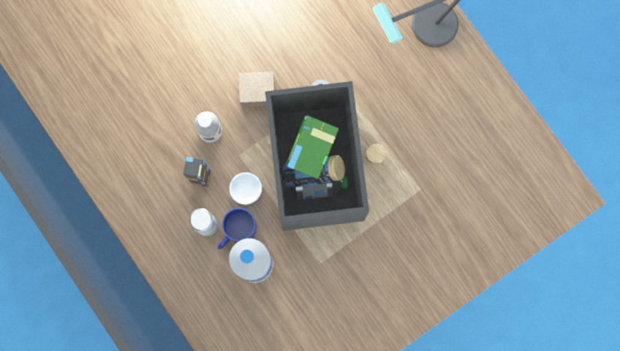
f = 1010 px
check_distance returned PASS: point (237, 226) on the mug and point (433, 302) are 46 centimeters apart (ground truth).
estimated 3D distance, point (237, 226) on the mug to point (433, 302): 46 centimeters
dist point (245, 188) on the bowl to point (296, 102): 23 centimeters
